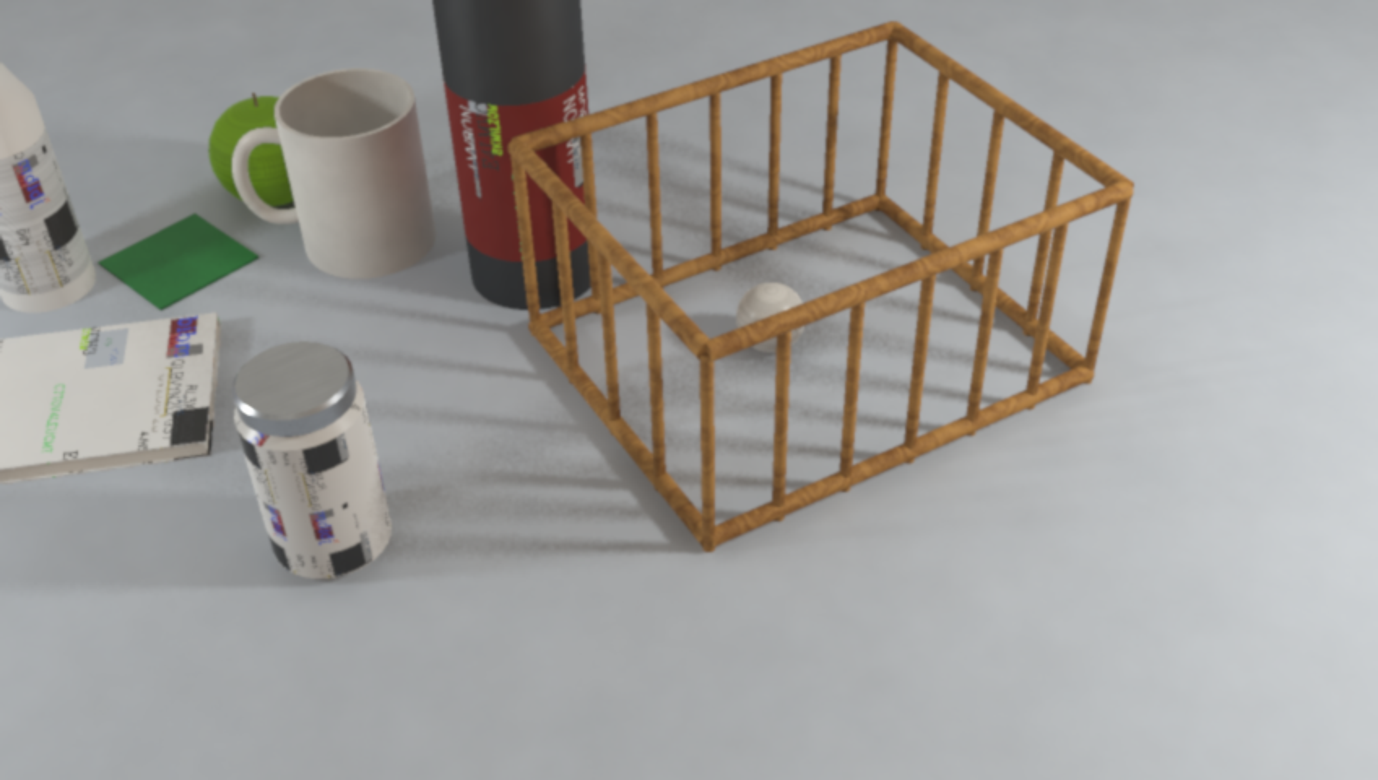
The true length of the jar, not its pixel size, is 13 centimetres.
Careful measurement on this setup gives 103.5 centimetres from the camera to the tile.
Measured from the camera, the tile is 103.5 centimetres away.
